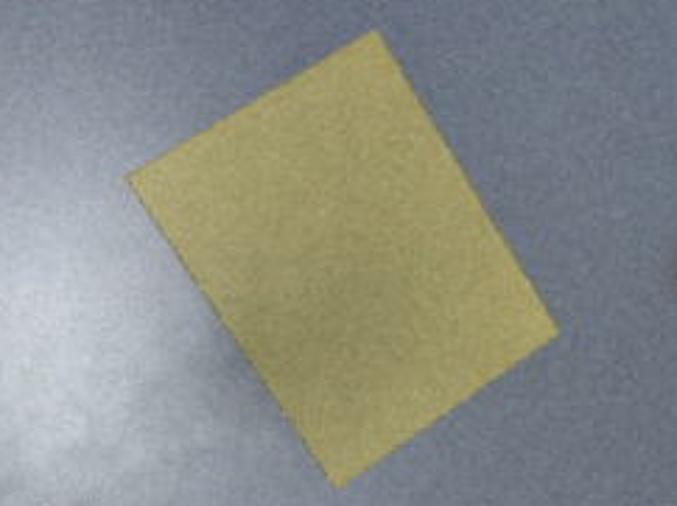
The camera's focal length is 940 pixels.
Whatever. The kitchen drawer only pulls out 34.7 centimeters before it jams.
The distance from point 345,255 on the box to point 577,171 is 9.5 centimeters.
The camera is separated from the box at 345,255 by 30.3 centimeters.
